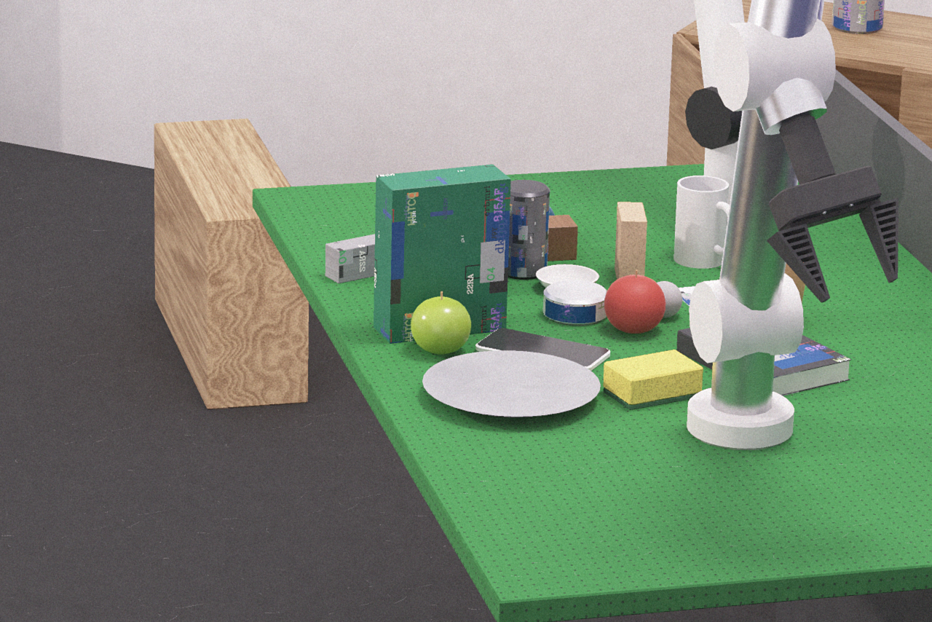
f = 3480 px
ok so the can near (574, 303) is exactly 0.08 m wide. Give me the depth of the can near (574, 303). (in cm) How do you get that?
Actual size = 8.0 cm (your figure)
Opposite edges: (543, 303), (603, 303)
Apparent size = 603 - 543 = 60 px
Distance = focal length * actual size / apparent size = 3480 * 8.0 / 60 = 464.0 cm
